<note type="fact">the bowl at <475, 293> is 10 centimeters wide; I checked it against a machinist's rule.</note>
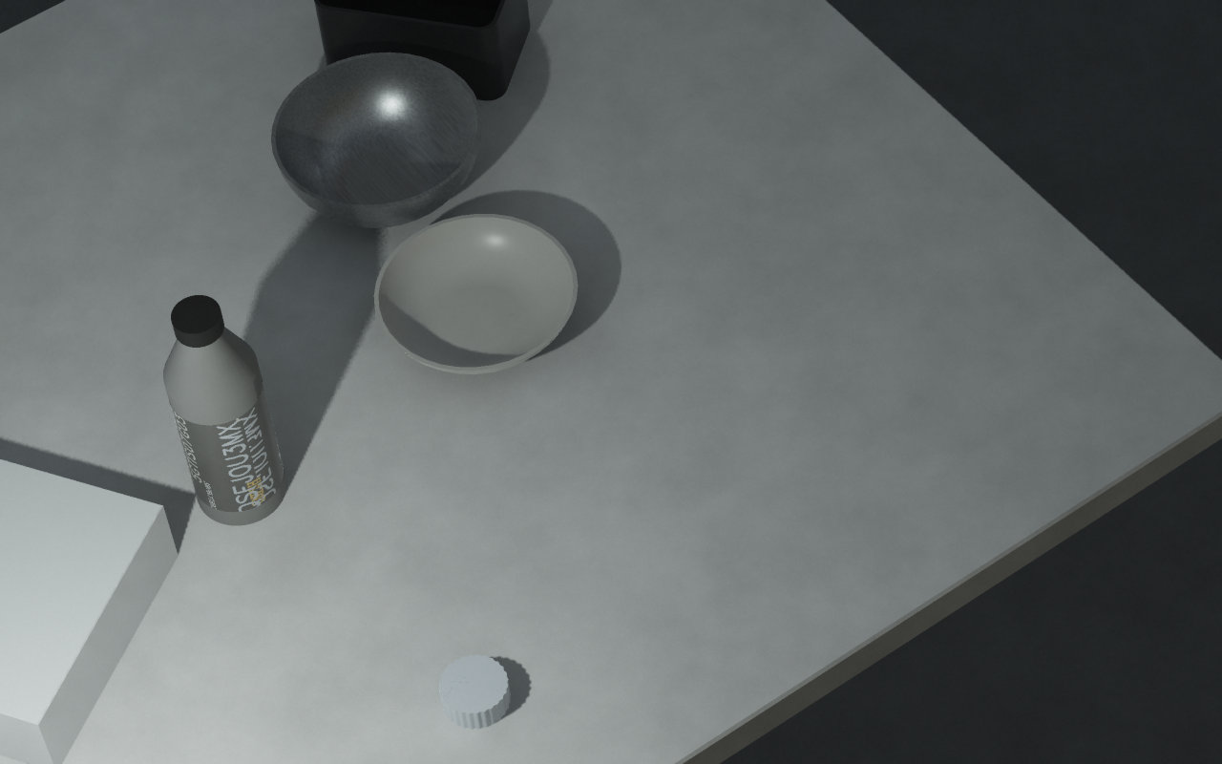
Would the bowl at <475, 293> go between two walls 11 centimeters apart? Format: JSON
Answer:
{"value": true}
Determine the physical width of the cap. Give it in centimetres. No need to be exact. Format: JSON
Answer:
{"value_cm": 3}
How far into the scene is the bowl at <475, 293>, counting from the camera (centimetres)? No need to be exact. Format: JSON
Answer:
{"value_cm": 155}
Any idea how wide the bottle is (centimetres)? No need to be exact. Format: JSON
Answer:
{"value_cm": 4}
